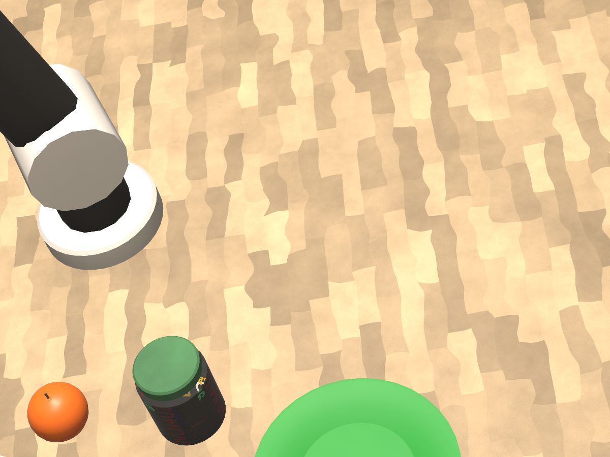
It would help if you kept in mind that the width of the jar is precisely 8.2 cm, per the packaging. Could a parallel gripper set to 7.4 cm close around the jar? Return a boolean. false
